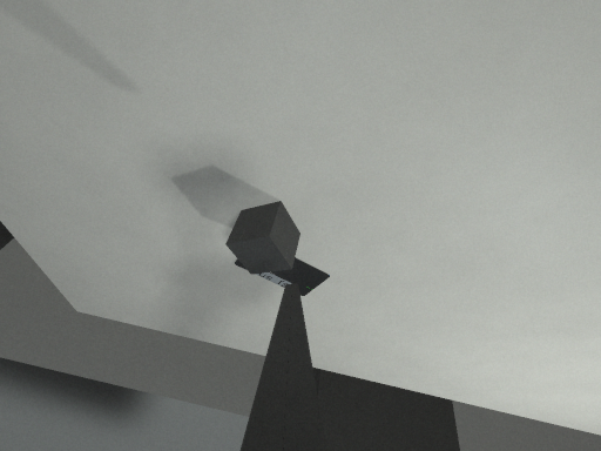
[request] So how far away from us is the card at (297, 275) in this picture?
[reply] ~30.7 cm
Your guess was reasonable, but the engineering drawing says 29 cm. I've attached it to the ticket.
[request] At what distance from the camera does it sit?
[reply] 29 cm
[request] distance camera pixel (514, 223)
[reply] ~20.4 cm
